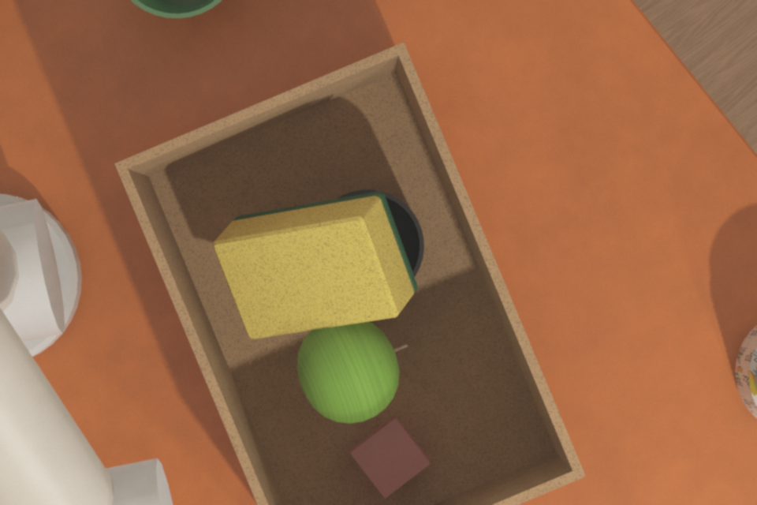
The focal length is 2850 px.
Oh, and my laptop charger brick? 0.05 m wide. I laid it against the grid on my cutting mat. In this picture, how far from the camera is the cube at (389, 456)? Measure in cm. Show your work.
True size ≈ 4.0 cm
Endpoints: (367, 474), (413, 438)
Size in pixels = √((413 − 367)² + (474 − 438)²) = 58 px
Depth = focal length × true size / size in pixels = 2850 × 4.0 / 58 = 196.6 cm
